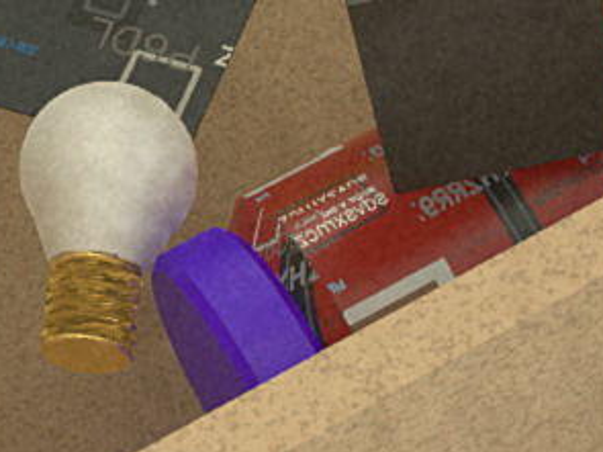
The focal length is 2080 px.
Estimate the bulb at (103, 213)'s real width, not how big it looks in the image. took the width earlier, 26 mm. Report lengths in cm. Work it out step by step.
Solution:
Actual span = 2.6 cm (as stated)
No estimate is needed, so the answer is 2.6 cm.
